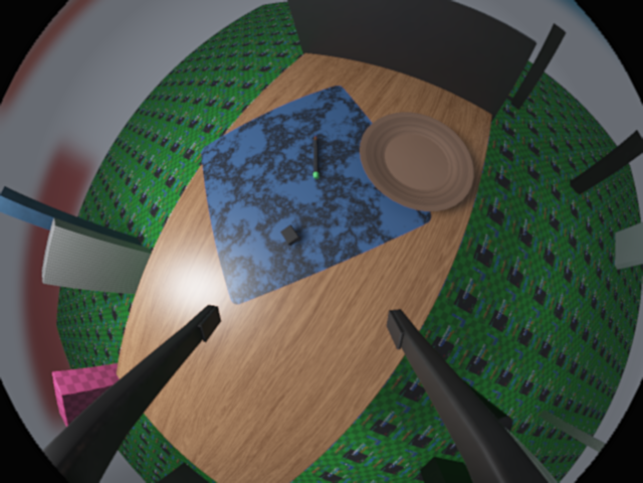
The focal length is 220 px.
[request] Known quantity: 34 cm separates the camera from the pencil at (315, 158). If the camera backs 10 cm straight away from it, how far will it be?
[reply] 44 cm
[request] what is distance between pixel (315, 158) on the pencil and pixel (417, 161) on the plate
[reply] 17 cm
